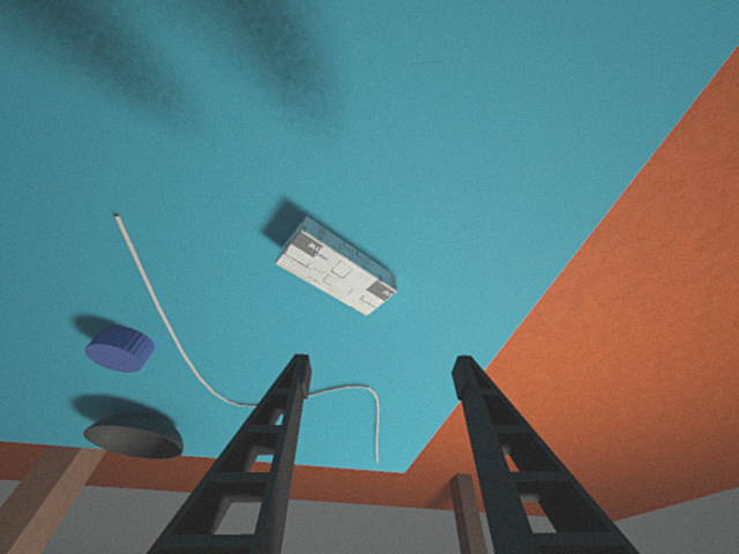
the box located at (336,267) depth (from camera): 22.1 cm.
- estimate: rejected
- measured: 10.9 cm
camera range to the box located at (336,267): 10.9 cm.
